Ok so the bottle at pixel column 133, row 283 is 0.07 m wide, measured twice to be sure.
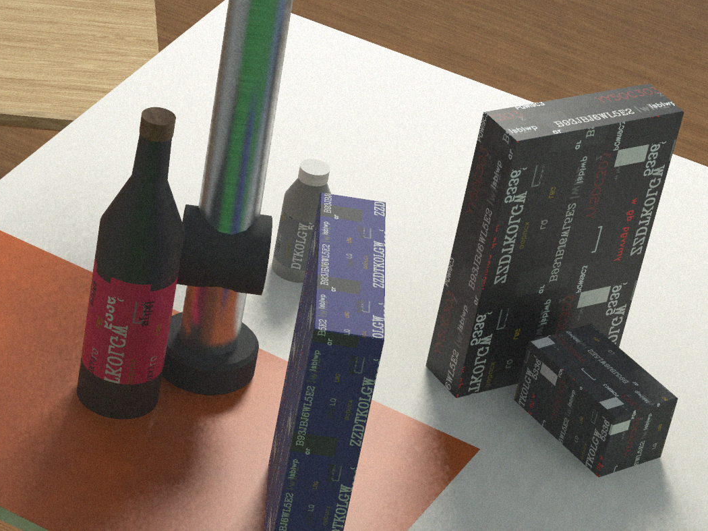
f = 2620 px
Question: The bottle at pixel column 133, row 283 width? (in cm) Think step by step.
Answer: Actual size ≈ 7.0 cm (from the question)
No estimate is needed, so the answer is 7.0 cm.
